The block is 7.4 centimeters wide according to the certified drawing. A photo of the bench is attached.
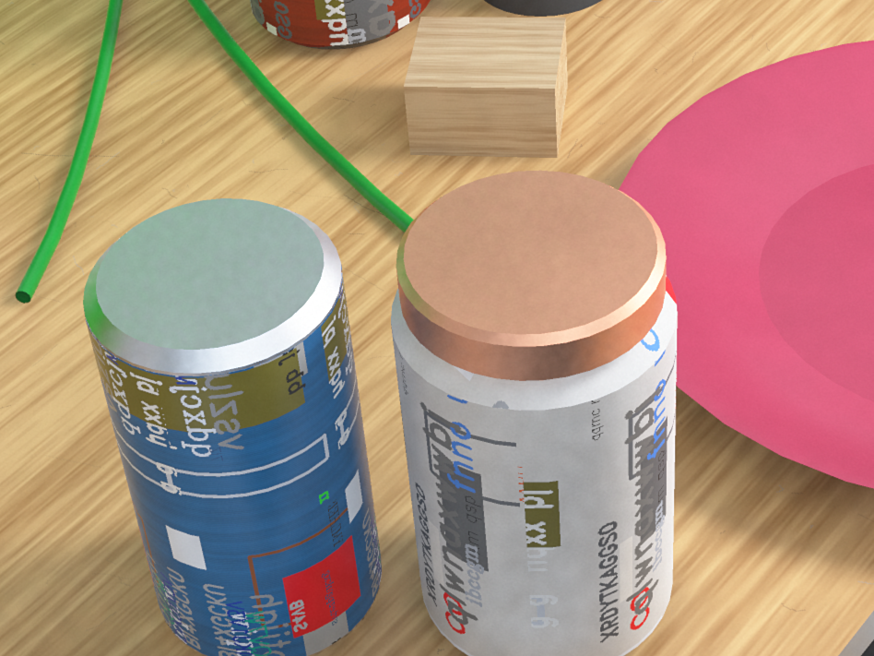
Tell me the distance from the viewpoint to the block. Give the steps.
Actual span ≈ 7.4 cm (as stated)
Edges: (404, 86), (566, 87)
Span in the image = sqrt((566 - 404)^2 + (87 - 86)^2) = 162 px
Focal length ≈ 1940 px
Depth = focal length * actual span / span in the image = 1940 * 7.4 / 162 = 88.6 cm
